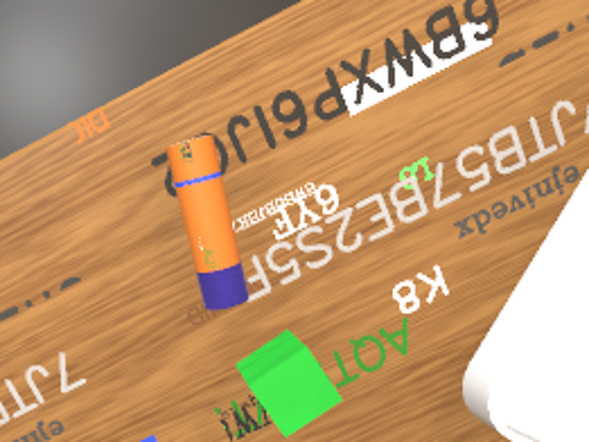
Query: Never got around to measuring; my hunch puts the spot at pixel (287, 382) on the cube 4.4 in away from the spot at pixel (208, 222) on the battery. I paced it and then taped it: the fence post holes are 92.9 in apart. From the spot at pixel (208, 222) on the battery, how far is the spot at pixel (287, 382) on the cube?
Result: around 2.7 in
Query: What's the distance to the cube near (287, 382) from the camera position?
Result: around 9 in
